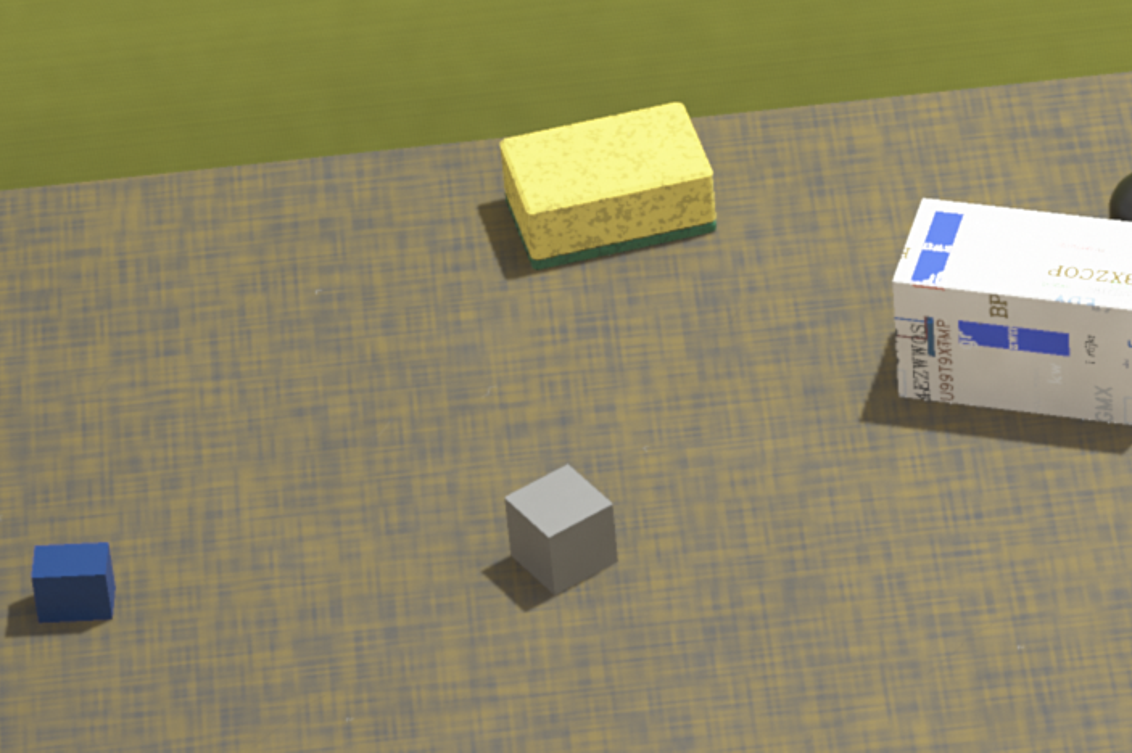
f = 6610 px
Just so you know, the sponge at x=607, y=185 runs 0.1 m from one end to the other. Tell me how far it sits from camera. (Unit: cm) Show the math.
True size = 10.0 cm (from the question)
Edge pixels: (509, 207), (707, 164)
Apparent size = √((707 - 509)² + (207 - 164)²) = 203 px
Distance = focal length · true size / apparent size = 6610 · 10.0 / 203 = 325.6 cm
